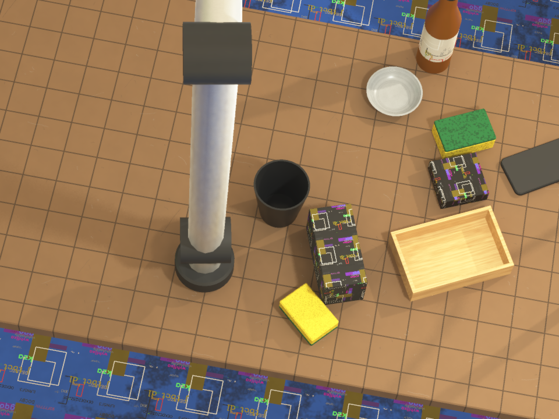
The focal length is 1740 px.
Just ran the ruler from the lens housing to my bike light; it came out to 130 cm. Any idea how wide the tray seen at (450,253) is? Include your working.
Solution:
Distance ≈ 286.2 cm
Edges: (441, 219), (460, 287)
Span in the image = sqrt((460 - 441)^2 + (287 - 219)^2) = 71 px
Actual span = distance * span in the image / focal length = 286.2 * 71 / 1740 = 11.7 cm
